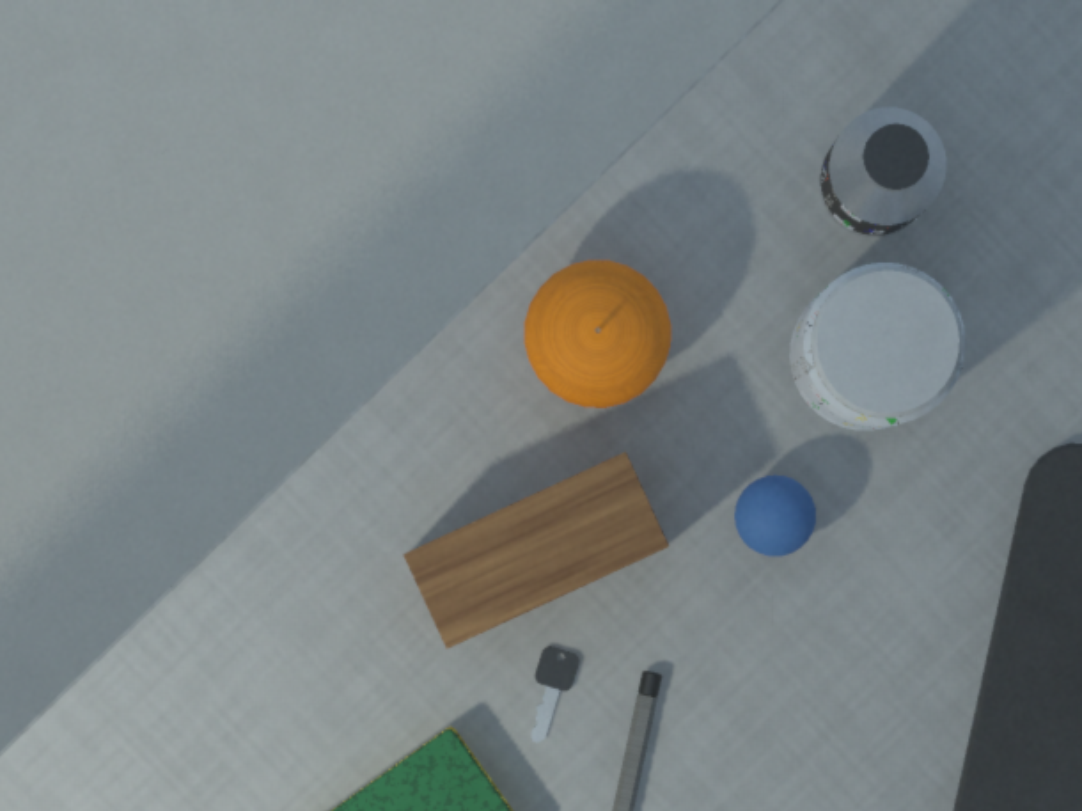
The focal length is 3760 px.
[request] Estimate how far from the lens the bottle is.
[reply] Approx. 1.71 m
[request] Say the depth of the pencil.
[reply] Approx. 1.84 m
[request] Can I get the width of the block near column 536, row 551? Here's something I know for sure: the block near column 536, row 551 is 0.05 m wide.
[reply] 0.05 m
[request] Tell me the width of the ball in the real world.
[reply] Approx. 0.04 m
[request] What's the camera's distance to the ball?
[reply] Approx. 1.85 m
